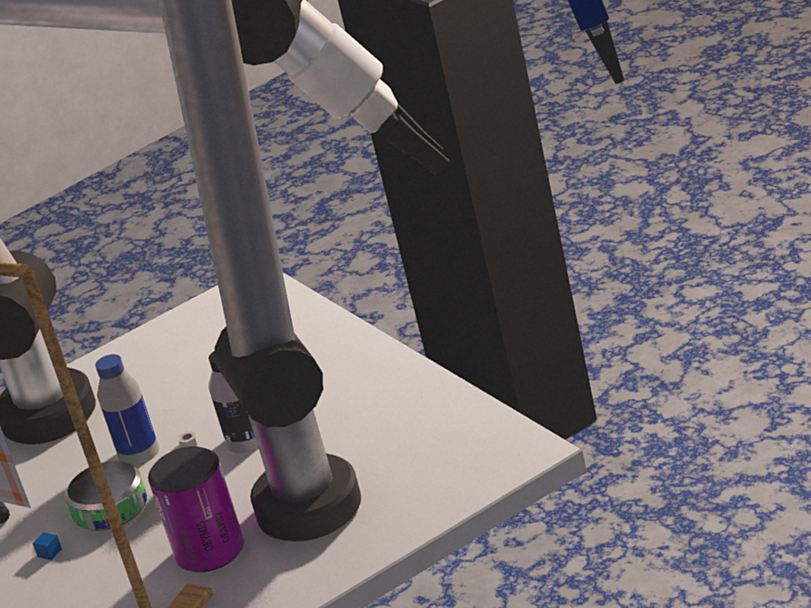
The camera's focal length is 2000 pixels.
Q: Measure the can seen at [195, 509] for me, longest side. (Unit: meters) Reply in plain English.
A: around 0.13 m
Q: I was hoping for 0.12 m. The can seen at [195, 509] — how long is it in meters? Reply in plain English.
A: Around 0.13 m long.
